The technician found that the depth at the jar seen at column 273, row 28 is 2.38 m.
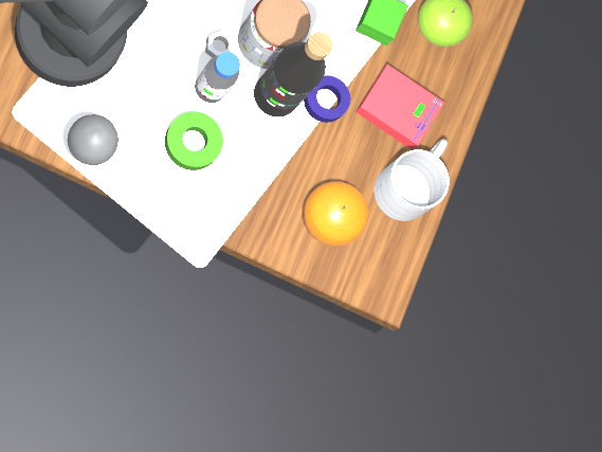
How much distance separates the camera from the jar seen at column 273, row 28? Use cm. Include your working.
Depth ≈ 238.0 cm, as given
No estimate is needed, so the answer is 238.0 cm.
